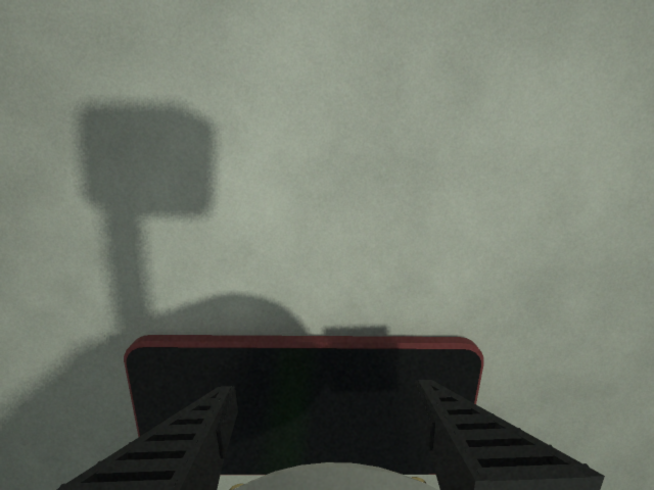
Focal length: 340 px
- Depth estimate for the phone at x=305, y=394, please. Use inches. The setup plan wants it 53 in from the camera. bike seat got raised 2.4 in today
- It's 6.1 in away.
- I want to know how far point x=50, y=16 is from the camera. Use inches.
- Somewhere near 4.5 in.
